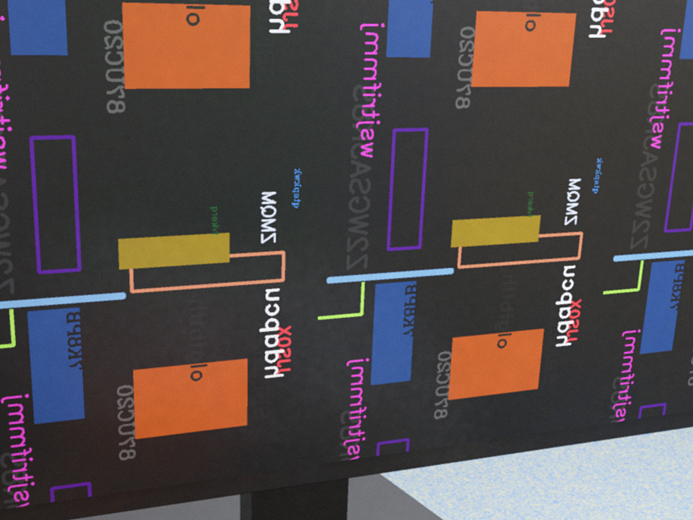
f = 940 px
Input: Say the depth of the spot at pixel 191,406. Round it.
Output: approx. 46 cm
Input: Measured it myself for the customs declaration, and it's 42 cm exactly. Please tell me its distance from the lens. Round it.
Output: 42 cm
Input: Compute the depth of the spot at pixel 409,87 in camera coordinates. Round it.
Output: approx. 41 cm
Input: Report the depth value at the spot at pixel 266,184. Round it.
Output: approx. 40 cm
